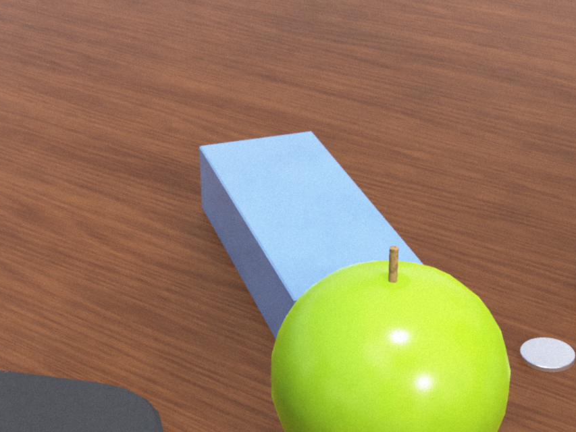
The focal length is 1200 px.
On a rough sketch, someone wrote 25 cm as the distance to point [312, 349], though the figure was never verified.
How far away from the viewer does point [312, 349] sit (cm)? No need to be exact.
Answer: Estimated at 32 cm.
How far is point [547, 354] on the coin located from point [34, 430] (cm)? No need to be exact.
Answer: About 17 cm, straight-line.
